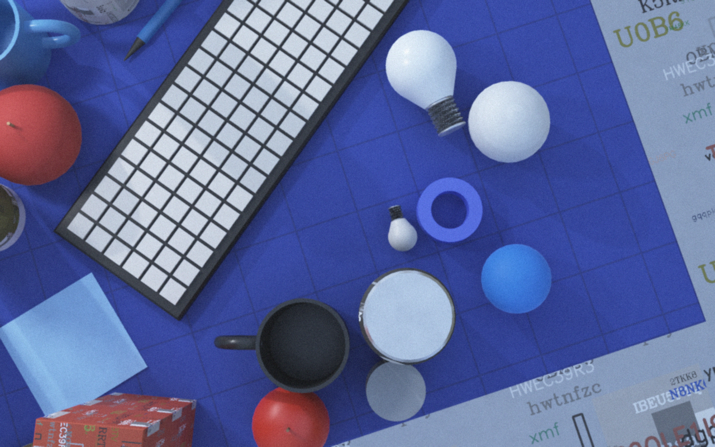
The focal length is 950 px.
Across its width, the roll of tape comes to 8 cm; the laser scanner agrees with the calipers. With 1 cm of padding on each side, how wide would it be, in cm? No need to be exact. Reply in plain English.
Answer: It works out to 10 cm.
